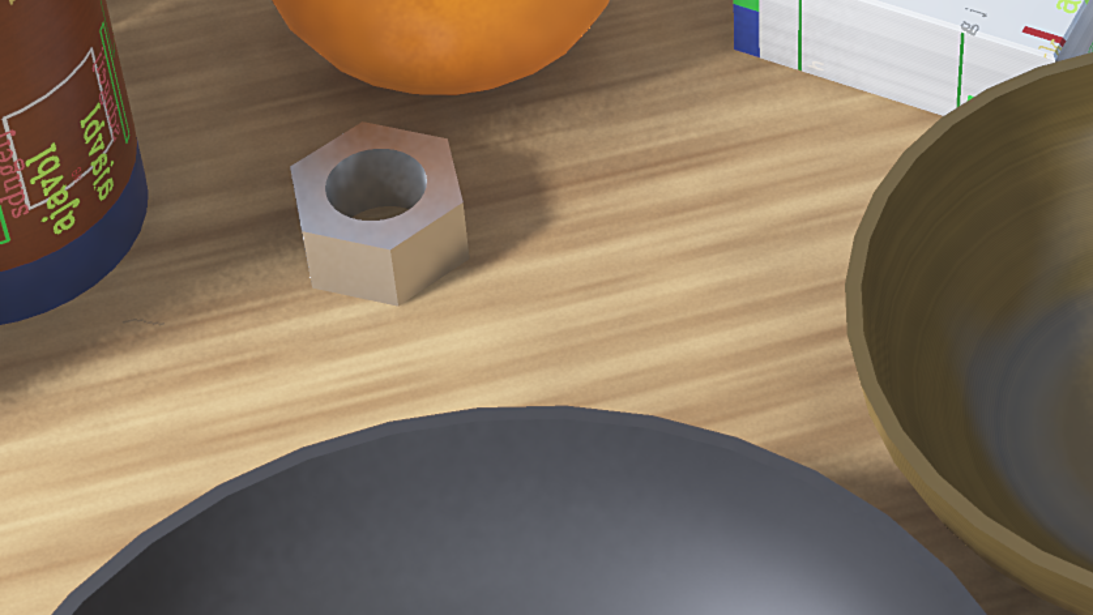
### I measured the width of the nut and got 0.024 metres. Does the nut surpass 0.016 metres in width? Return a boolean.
true

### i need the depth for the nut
approx. 0.436 metres

